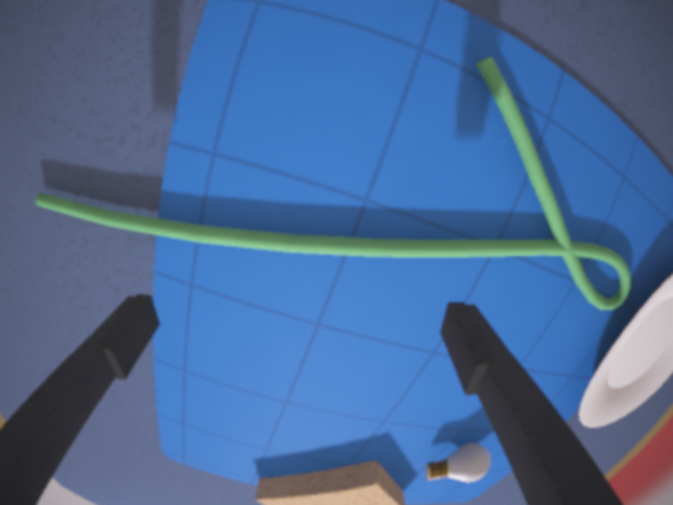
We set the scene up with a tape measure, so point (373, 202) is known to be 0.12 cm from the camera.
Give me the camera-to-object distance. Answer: That 0.12 cm doesn't fit this picture. I'd estimate 0.116m.
